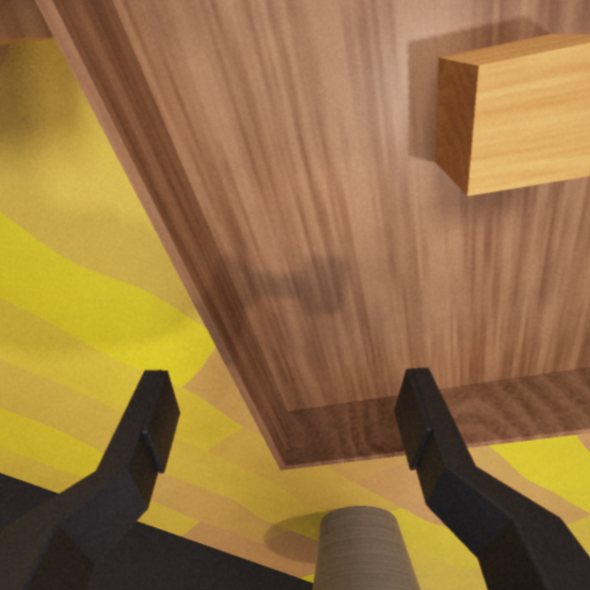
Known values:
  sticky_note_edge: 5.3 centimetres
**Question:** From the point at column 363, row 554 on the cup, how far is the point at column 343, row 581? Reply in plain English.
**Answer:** Measured in 3D, the distance from the point at column 363, row 554 on the cup to the point at column 343, row 581 is 2.2 centimetres.

